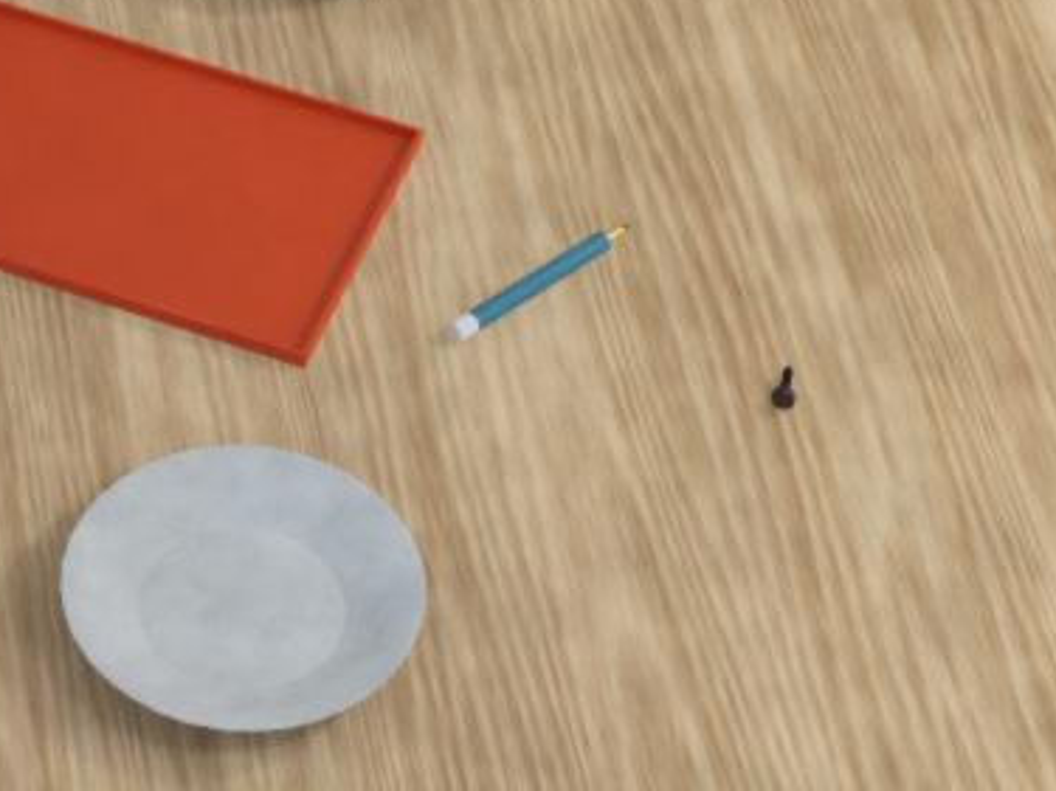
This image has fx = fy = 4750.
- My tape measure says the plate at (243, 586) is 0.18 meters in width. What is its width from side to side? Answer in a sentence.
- It's 0.18 meters, as stated.
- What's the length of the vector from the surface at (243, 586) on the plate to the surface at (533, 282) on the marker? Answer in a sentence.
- I get 0.26 meters.
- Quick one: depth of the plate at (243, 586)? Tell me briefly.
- 2.39 meters.
